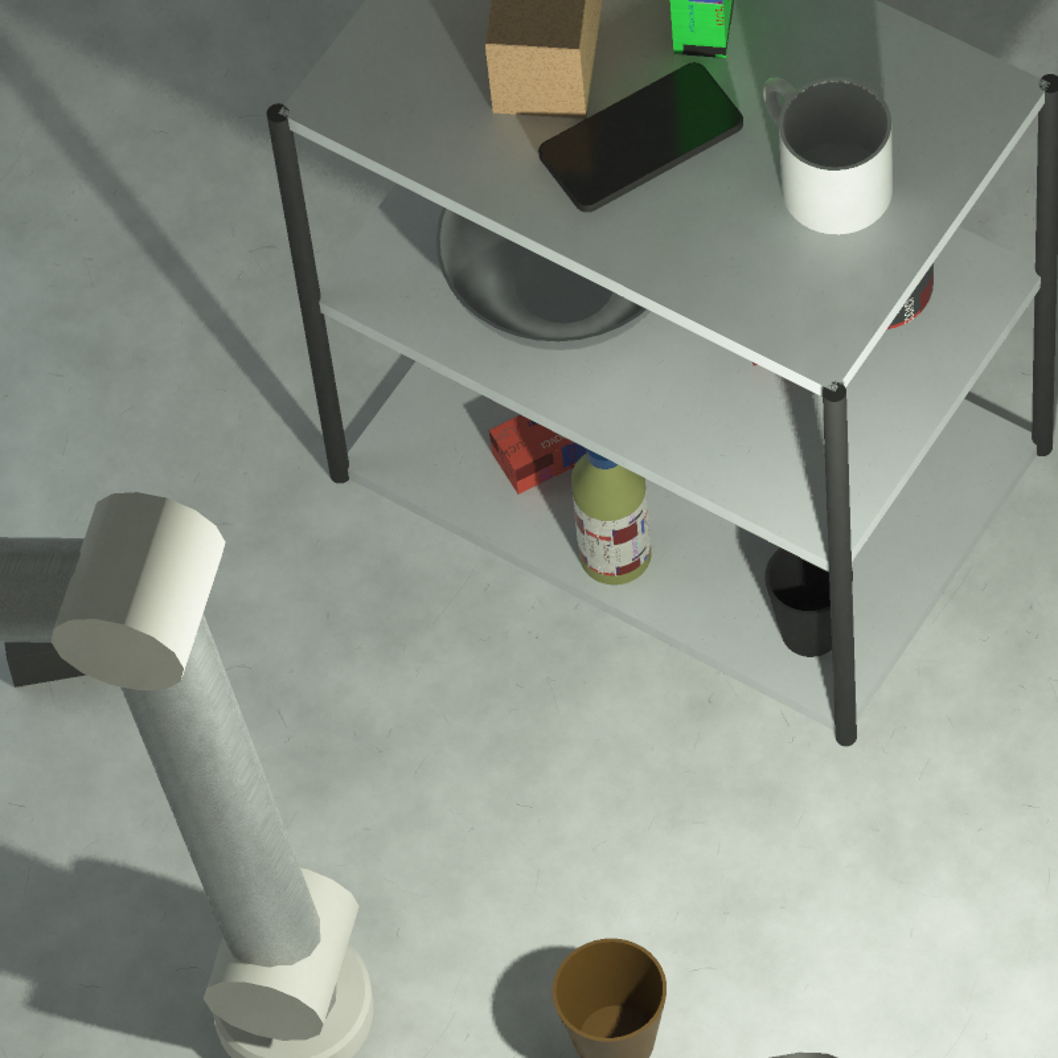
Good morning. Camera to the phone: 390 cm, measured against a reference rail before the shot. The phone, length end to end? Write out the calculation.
Depth ≈ 390.0 cm, as given
Endpoints: (558, 182), (723, 91)
Apparent size = √((723 - 558)² + (182 - 91)²) = 188 px
Focal length ≈ 6000 px
True size = depth × apparent size / focal length = 390.0 × 188 / 6000 = 12.2 cm
